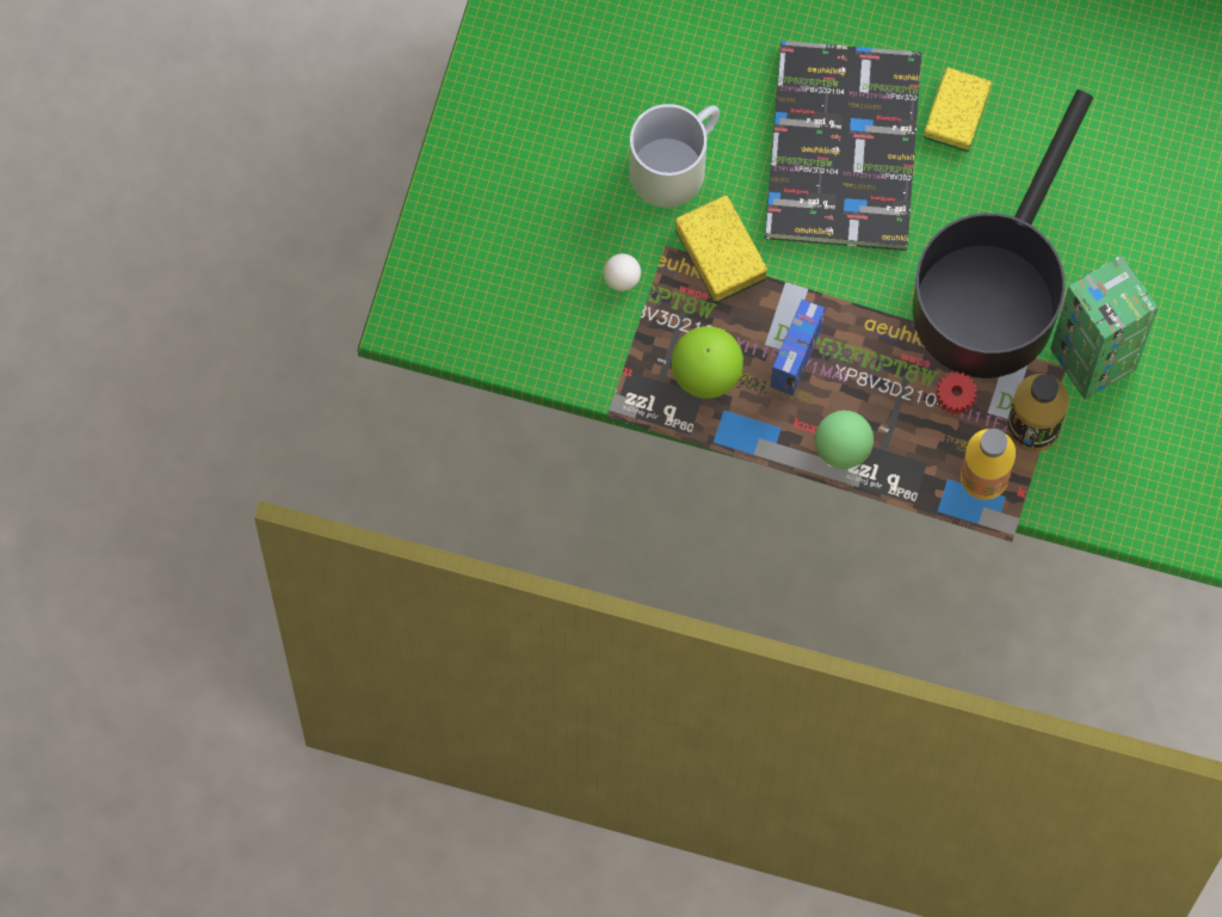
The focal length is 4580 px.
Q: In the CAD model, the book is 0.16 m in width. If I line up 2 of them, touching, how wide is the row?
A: 0.32 m.
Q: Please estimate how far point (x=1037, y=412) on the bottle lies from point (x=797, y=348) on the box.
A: 0.28 m.
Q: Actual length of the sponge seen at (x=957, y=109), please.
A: 0.09 m.
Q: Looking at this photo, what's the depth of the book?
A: 5.21 m.
